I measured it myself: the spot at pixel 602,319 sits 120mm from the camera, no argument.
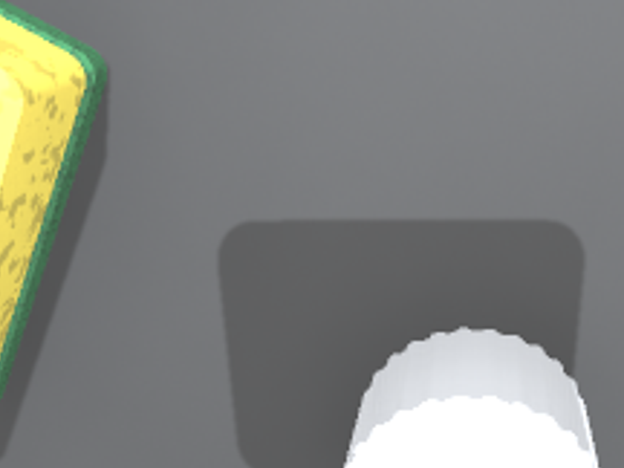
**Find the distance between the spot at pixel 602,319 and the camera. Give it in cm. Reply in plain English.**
It's 12 cm, as stated.

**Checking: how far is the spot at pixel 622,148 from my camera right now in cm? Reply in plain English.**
The depth is 11.1 cm.

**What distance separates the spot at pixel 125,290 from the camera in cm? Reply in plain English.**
13.5 cm.

